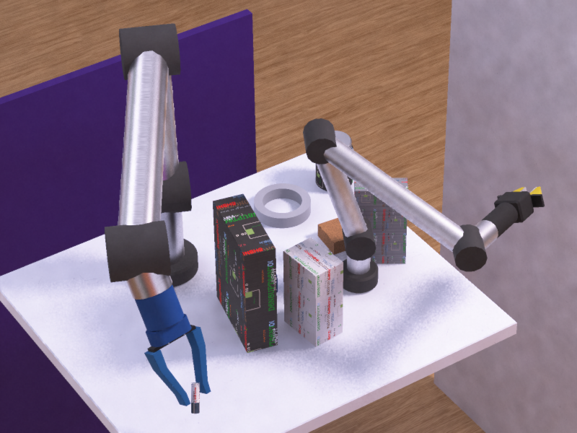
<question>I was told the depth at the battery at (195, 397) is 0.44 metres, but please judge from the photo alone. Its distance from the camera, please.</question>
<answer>Approx. 3.25 metres.</answer>
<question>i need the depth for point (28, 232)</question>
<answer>Approx. 3.97 metres.</answer>
